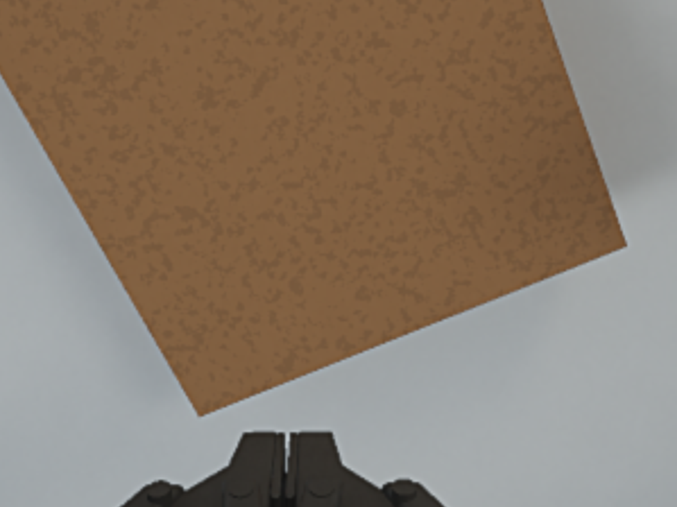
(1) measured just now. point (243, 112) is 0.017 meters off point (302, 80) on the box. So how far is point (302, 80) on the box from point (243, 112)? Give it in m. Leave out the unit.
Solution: 0.017
